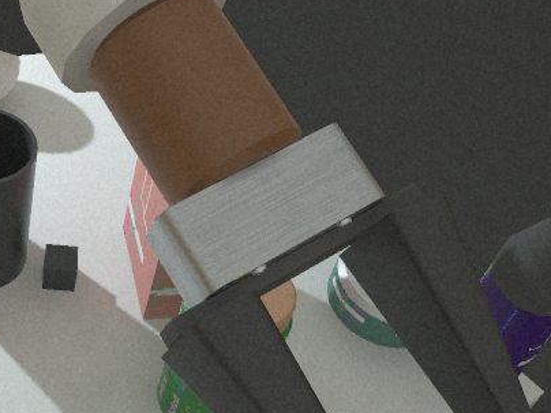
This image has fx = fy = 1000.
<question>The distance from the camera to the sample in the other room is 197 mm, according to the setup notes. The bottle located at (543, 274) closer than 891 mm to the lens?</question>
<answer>yes</answer>
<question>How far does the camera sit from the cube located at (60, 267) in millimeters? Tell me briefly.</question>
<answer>Roughly 671 mm.</answer>
